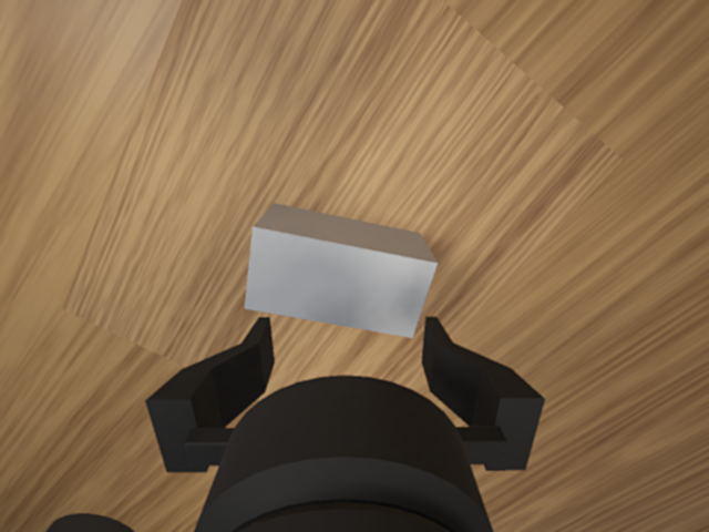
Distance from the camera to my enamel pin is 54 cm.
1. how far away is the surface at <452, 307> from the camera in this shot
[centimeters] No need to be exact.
24 cm
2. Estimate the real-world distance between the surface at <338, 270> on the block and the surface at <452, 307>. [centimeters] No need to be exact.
10 cm
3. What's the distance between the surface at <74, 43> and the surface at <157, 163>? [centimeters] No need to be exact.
7 cm
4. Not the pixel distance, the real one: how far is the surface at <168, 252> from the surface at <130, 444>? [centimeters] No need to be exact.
19 cm
